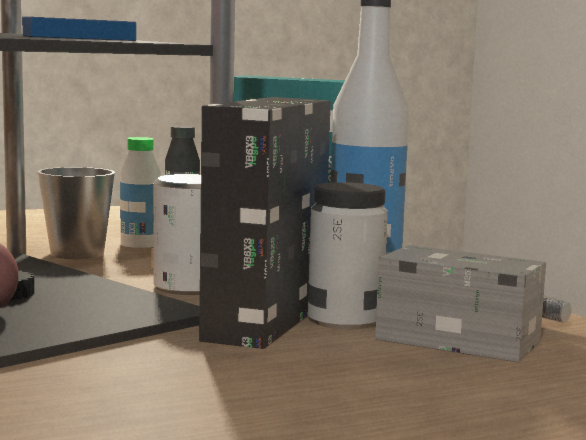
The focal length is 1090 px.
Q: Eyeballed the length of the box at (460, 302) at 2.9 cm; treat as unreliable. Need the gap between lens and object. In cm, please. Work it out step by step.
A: Actual span ≈ 14.1 cm
Endpoints: (377, 293), (541, 313)
Span in pixels = √((541 - 377)² + (313 - 293)²) = 165 px
Depth = focal length × actual span / span in pixels = 1090 × 14.1 / 165 = 93.1 cm
